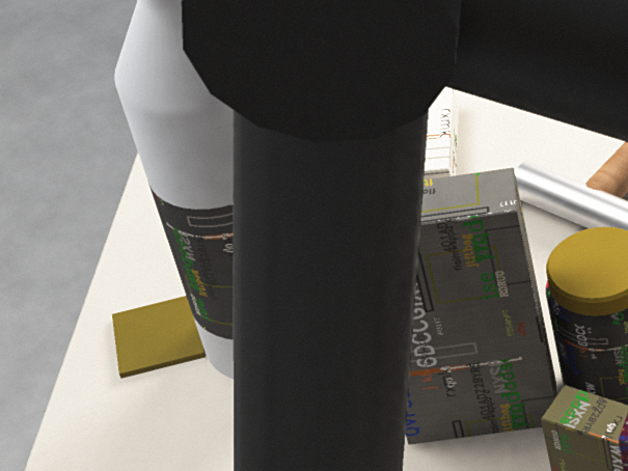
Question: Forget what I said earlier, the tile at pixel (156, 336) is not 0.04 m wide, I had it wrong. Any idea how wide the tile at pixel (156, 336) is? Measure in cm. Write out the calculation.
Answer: Depth ≈ 164.2 cm
Edges: (115, 346), (195, 326)
Size in pixels = √((195 − 115)² + (346 − 326)²) = 82 px
Focal length ≈ 2500 px
Real size = depth × size in pixels / focal length = 164.2 × 82 / 2500 = 5.4 cm
